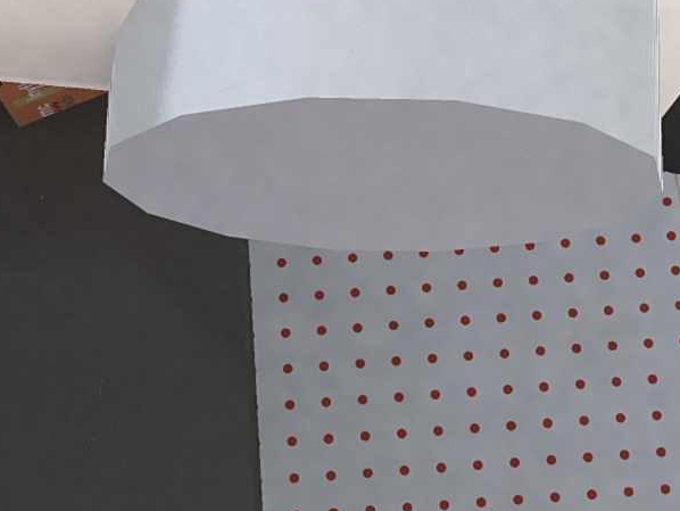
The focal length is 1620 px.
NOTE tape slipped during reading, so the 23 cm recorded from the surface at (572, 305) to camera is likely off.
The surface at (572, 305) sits 162.4 cm from the camera.
